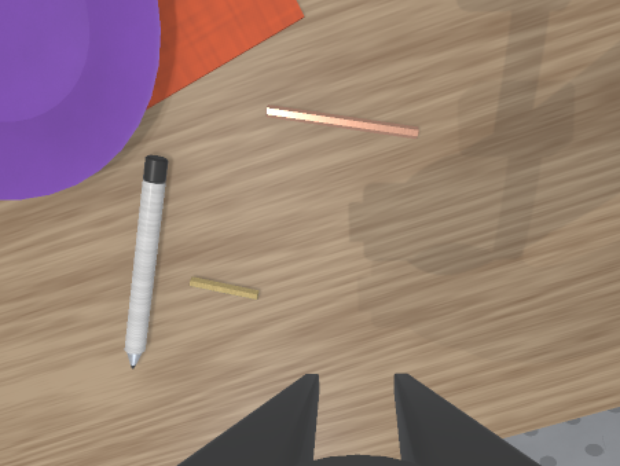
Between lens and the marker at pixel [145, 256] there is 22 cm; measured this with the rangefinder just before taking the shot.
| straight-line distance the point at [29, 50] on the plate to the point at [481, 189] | 20 cm. |
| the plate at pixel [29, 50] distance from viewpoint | 20 cm. |
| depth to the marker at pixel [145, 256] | 22 cm. |
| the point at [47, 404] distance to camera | 26 cm. |
